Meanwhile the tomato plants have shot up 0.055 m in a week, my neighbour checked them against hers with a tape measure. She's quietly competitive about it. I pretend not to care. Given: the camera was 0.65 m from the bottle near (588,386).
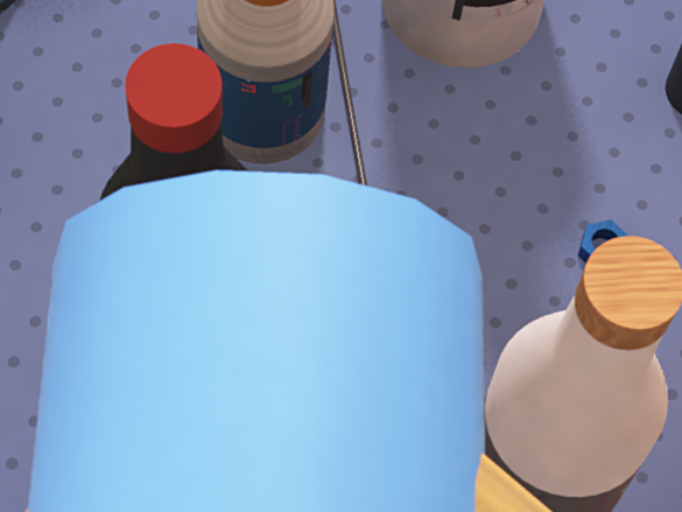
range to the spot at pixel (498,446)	0.712 m
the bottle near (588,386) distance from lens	0.65 m
